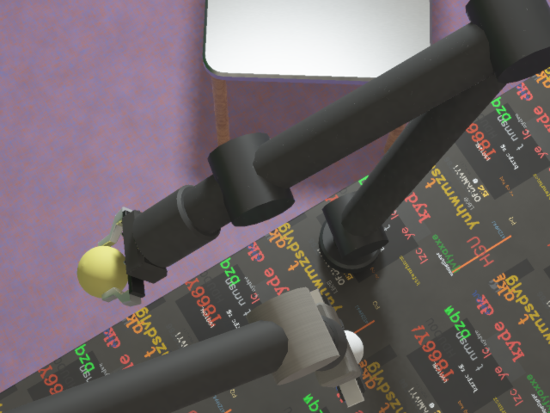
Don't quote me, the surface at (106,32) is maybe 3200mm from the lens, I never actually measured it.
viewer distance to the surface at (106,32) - 2645mm
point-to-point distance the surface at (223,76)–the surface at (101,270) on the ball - 991mm
